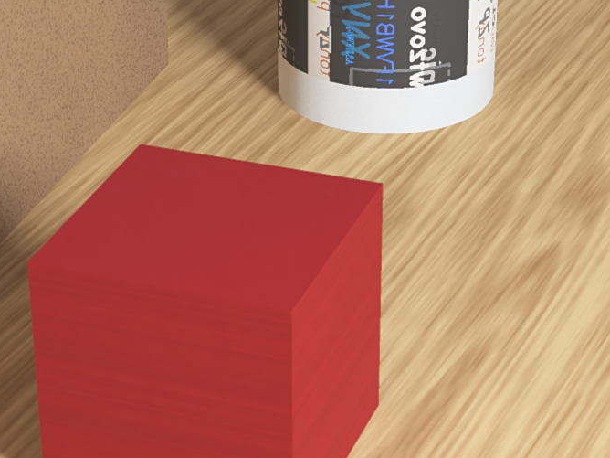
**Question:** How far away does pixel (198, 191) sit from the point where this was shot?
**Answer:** About 49 centimetres.

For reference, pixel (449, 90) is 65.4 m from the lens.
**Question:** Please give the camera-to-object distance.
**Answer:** I think there's been a mix-up: it looks like 65.4 centimetres, not 65.4 m.

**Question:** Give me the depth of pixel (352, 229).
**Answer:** That's 47.6 centimetres.

